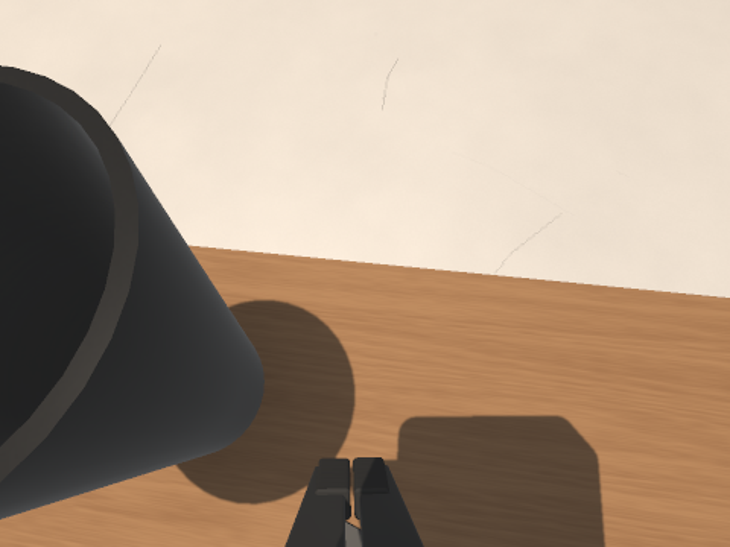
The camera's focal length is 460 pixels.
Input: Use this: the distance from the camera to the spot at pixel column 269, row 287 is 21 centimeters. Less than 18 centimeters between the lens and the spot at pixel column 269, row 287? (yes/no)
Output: no
